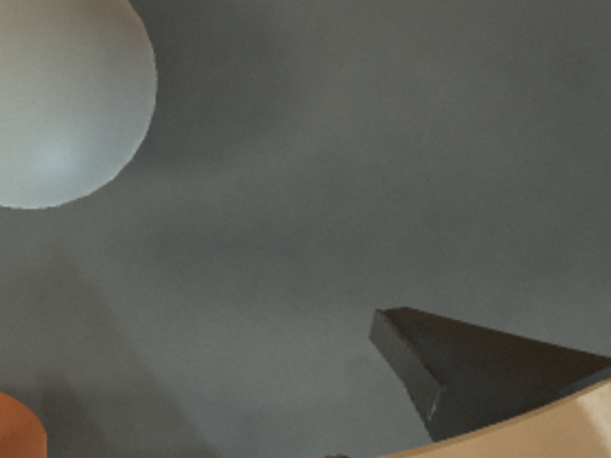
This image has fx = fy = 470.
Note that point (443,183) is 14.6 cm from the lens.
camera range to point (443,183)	14.6 cm.
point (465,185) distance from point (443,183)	1 cm.
